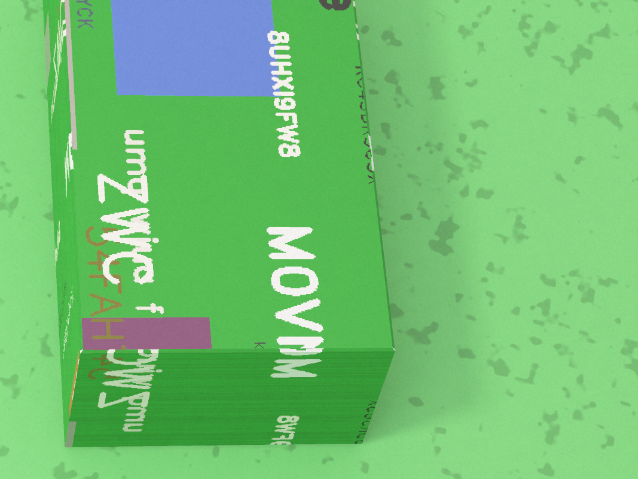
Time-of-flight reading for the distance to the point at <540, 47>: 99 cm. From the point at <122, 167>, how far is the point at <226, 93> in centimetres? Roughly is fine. approx. 4 cm
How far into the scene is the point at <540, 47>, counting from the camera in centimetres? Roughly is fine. 99 cm
